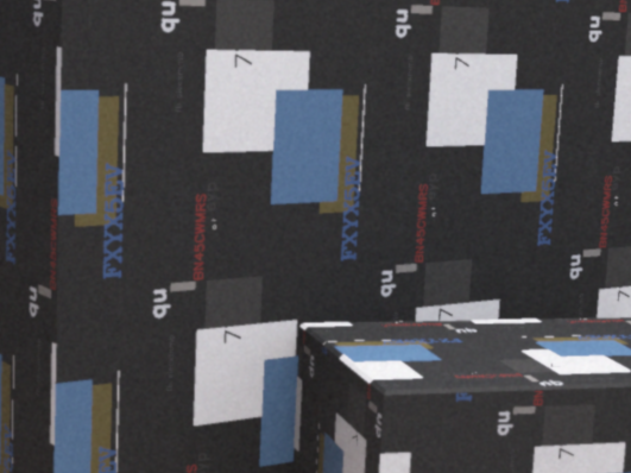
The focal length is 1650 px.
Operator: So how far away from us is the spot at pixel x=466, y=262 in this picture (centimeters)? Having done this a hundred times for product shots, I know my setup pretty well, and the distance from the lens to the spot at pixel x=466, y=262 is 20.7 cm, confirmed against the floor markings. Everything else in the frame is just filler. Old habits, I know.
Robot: The answer is 20.7 cm.
